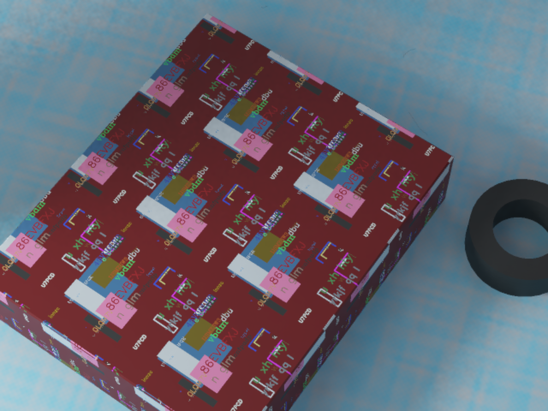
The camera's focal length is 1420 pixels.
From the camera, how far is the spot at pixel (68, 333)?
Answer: About 0.629 m.
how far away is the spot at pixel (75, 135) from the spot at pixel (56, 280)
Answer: About 0.11 m.
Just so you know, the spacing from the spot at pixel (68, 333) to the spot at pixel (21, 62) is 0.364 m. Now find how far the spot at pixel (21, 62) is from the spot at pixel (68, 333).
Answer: 0.364 m.
